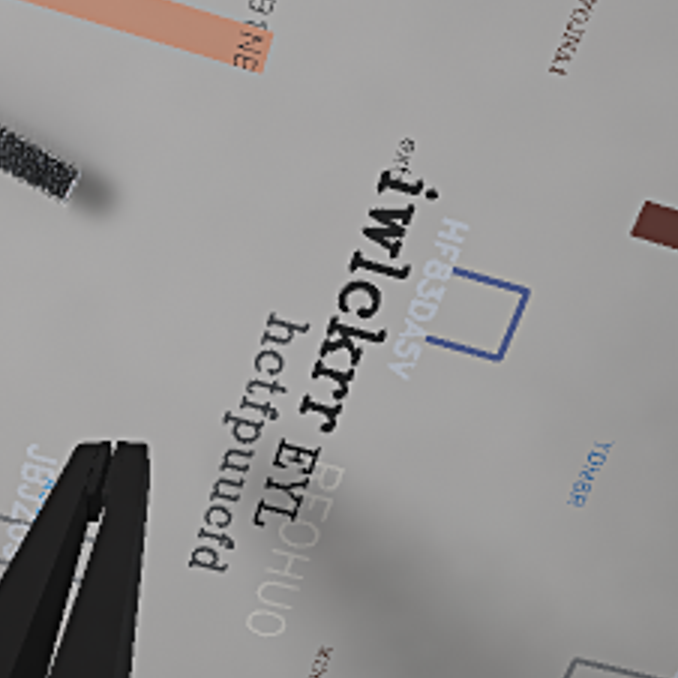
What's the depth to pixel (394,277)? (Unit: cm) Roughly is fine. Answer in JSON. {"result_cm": 20}
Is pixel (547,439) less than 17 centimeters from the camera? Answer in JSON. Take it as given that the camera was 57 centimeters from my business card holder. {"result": false}
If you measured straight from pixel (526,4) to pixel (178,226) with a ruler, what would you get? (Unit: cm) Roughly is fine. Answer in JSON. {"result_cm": 8}
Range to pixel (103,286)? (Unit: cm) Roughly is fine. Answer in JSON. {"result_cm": 20}
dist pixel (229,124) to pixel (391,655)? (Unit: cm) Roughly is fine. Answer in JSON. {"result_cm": 13}
